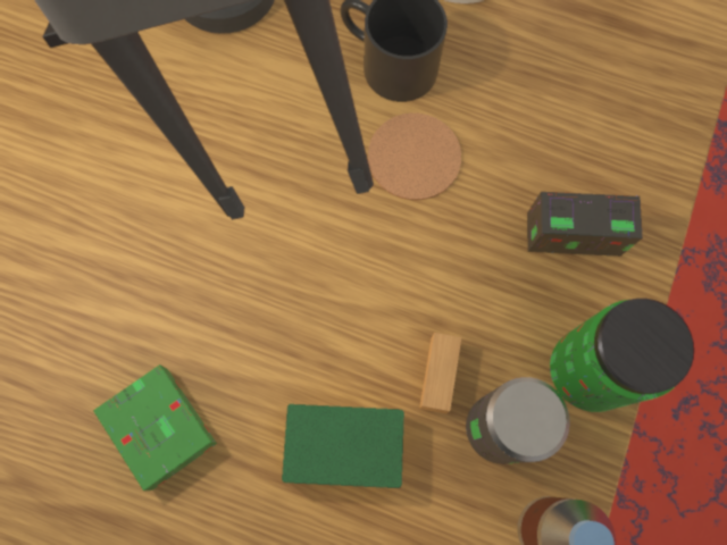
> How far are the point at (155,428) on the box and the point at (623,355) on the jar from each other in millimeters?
409 millimeters
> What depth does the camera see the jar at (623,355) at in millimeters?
568 millimeters
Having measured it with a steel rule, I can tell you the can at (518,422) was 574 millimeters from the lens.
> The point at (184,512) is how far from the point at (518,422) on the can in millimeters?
319 millimeters
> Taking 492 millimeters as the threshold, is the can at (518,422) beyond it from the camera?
yes
